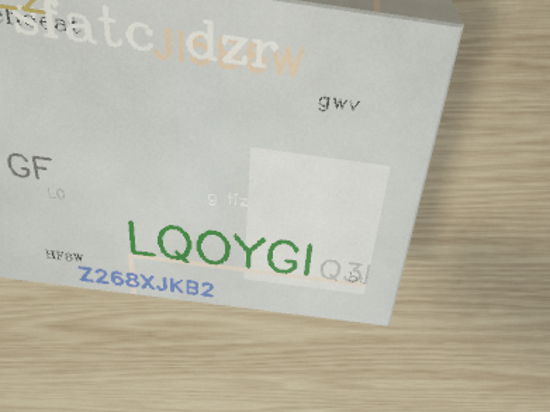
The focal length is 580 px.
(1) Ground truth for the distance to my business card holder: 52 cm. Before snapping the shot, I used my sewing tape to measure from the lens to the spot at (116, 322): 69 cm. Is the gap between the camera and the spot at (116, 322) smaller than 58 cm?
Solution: No.
